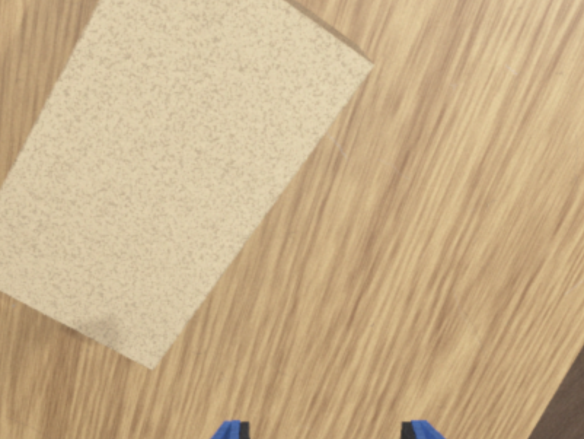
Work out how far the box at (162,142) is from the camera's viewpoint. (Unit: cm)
21.9 cm
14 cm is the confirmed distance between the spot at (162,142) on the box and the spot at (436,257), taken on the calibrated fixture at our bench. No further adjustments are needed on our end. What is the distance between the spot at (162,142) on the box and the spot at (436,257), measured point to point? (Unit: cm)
14 cm
